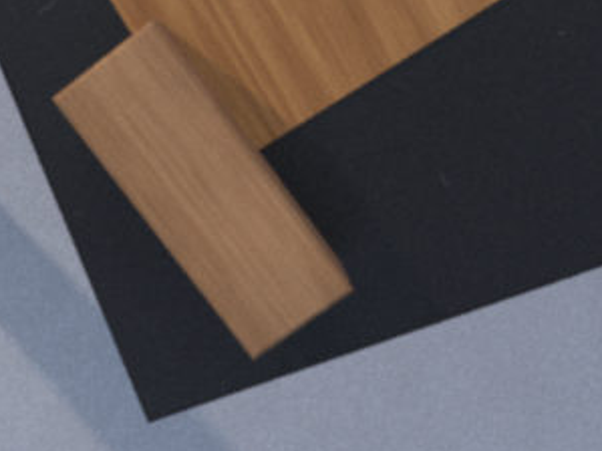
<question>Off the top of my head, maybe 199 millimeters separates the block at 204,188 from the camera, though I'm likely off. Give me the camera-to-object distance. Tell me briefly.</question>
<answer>About 246 millimeters from the camera.</answer>
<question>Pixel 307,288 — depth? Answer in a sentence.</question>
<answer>Pixel 307,288 sits about 252 millimeters away.</answer>
